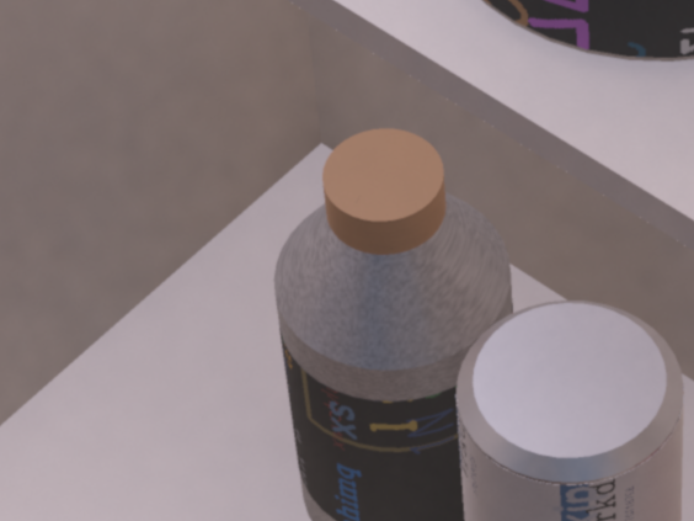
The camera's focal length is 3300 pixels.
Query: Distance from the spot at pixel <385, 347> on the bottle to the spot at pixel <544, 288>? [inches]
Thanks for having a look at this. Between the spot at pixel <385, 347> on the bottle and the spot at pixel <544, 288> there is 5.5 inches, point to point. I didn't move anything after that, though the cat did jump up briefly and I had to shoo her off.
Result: No need to estimate: it's 5.5 inches.
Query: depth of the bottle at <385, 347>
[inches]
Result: 32.5 inches.
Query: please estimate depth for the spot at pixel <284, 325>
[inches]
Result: 33.2 inches from the camera.
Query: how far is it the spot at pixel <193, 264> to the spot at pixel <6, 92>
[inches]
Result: Straight line: 5 inches.
